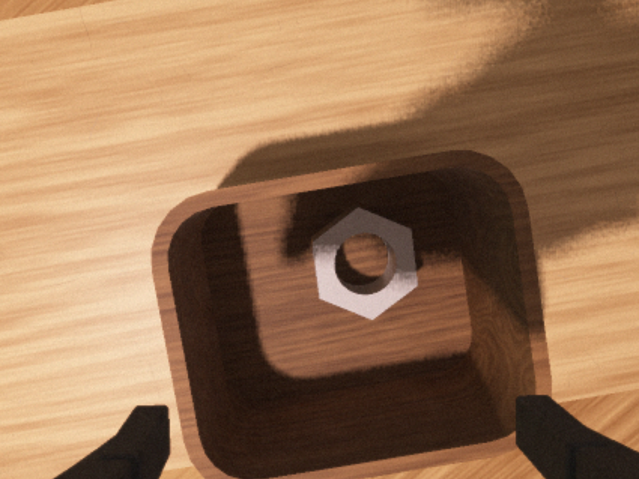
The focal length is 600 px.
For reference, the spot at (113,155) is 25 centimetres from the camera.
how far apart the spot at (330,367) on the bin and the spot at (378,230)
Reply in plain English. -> I get 6.7 centimetres.
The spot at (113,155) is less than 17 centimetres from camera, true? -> Nope
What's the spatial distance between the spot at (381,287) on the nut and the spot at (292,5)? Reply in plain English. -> It comes to 12.3 centimetres.
